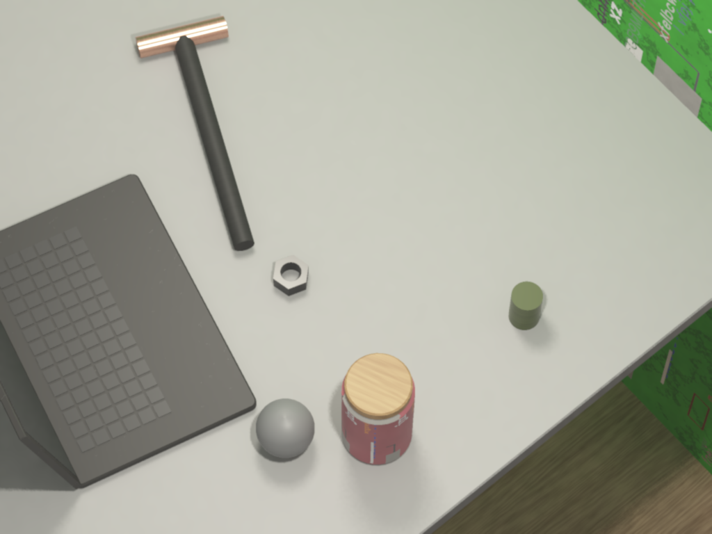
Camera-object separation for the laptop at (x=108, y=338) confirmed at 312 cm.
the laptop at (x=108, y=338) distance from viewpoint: 312 cm
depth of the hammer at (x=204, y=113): 323 cm
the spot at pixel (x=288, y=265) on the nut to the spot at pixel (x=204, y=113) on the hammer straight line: 22 cm
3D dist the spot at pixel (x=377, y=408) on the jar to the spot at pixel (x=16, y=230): 52 cm
